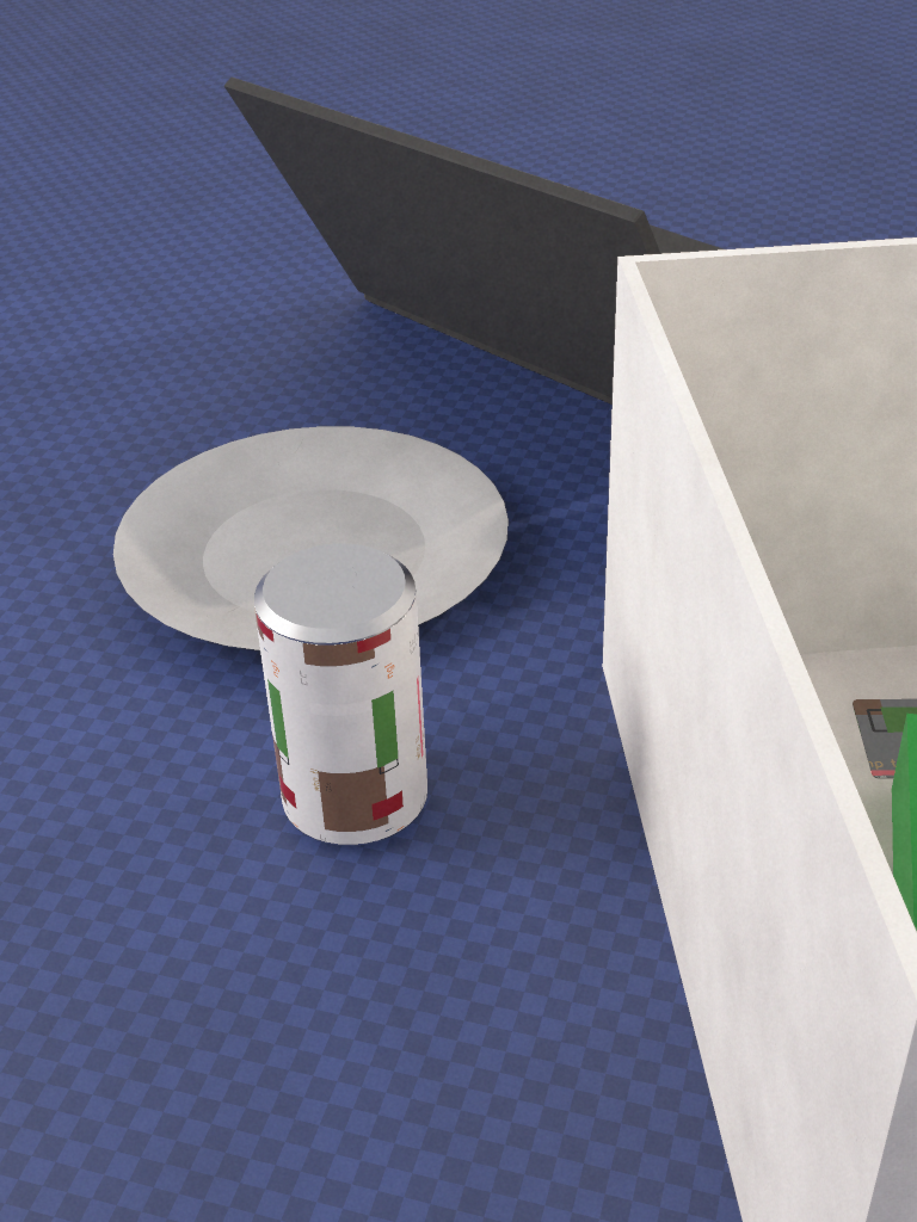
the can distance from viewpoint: 60.2 cm
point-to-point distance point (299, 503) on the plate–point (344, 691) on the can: 29.1 cm
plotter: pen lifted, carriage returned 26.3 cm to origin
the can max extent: 13.2 cm
